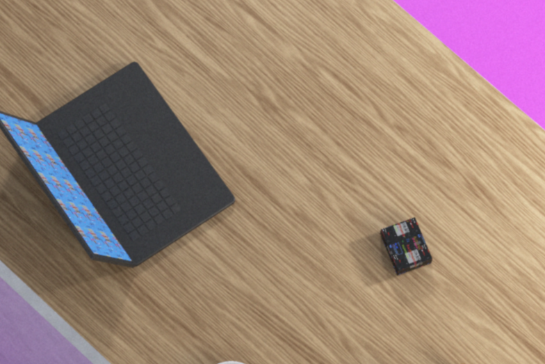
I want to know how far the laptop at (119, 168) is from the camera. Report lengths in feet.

15.3

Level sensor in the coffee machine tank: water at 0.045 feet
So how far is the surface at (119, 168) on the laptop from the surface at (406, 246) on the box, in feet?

1.9

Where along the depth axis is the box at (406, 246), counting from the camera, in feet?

15.1

